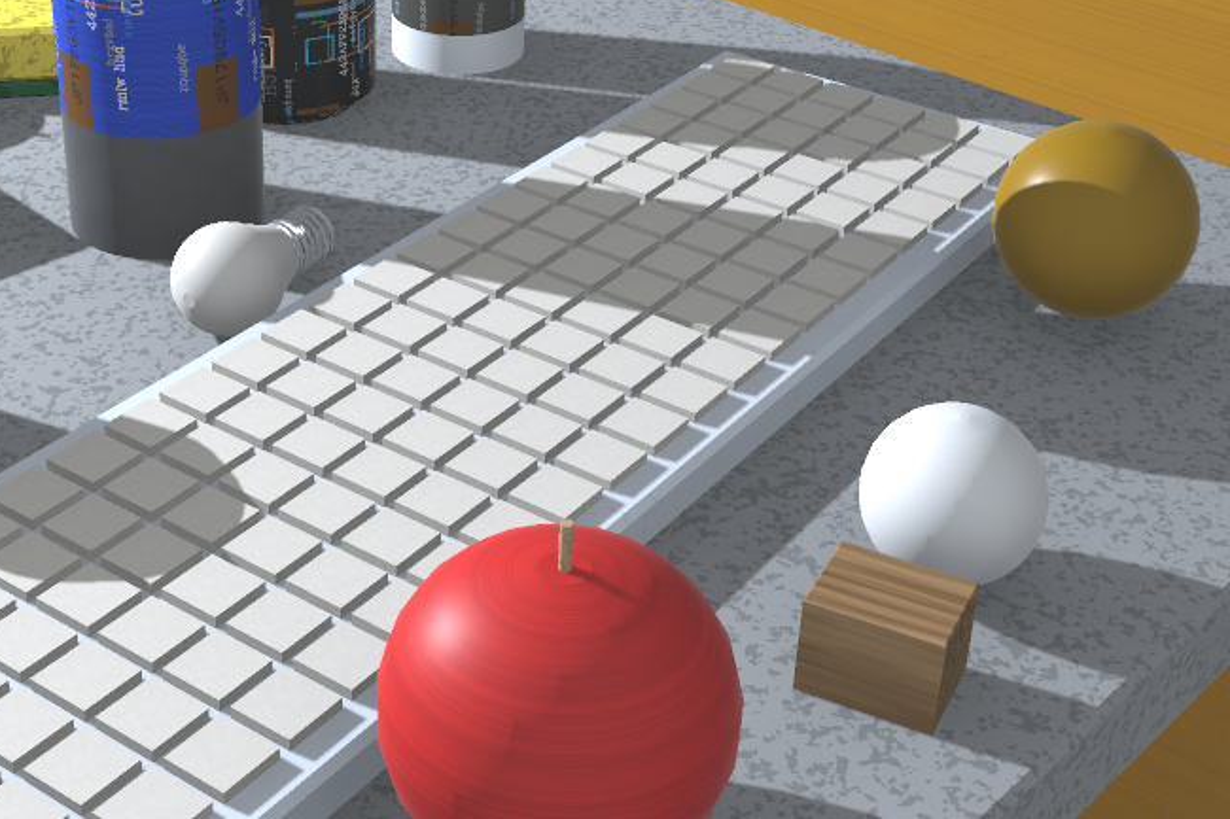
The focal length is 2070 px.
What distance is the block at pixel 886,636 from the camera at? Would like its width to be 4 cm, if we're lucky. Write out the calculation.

True span ≈ 3.8 cm
Edge pixels: (802, 609), (965, 663)
Span in pixels = sqrt((965 - 802)^2 + (663 - 609)^2) = 172 px
Distance = focal length * true span / span in pixels = 2070 * 3.8 / 172 = 45.7 cm
